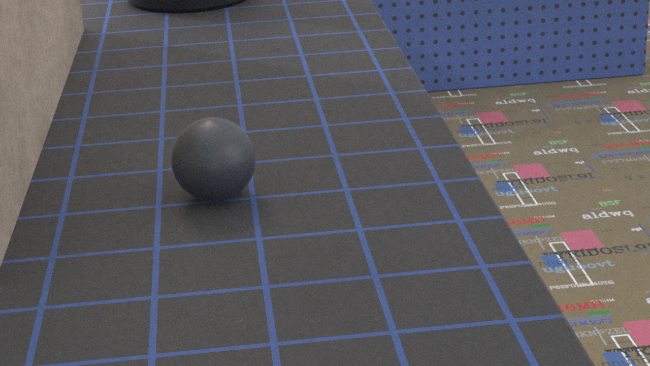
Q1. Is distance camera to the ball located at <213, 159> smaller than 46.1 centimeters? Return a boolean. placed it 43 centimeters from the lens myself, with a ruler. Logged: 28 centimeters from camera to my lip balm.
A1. true

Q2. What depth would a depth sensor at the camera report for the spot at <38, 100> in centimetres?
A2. 51.2 centimeters

